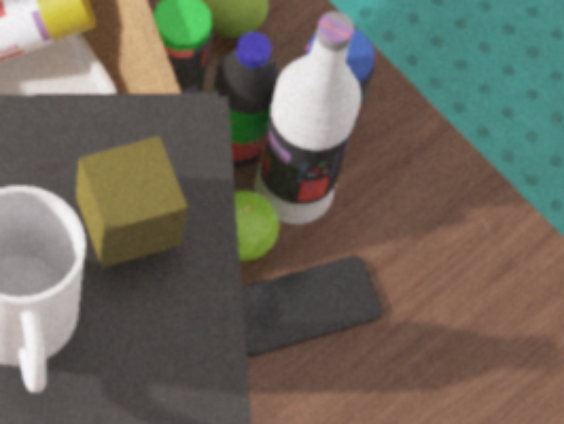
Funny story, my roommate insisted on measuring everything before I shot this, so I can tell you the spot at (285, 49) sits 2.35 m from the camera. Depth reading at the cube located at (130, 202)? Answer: 1.47 m.
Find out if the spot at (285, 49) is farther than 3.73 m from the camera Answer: No.
